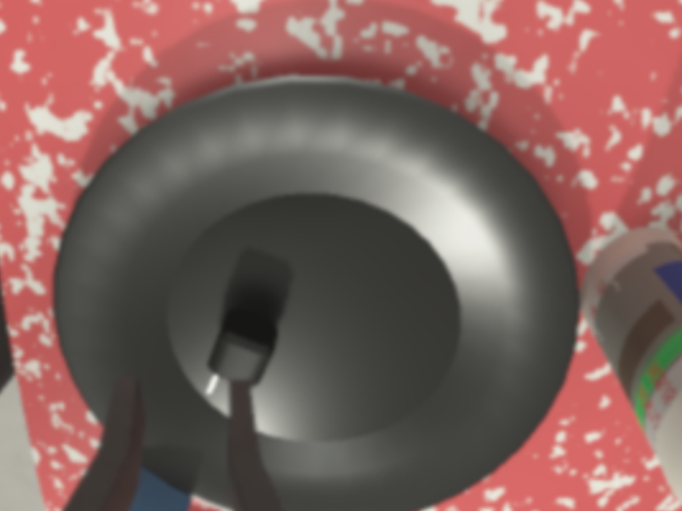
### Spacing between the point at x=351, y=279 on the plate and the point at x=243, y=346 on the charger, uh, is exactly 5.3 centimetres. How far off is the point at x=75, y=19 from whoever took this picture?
roughly 21.1 centimetres

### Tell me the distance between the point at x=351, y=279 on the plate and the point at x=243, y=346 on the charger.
5.3 centimetres

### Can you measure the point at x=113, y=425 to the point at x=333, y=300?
roughly 15.1 centimetres

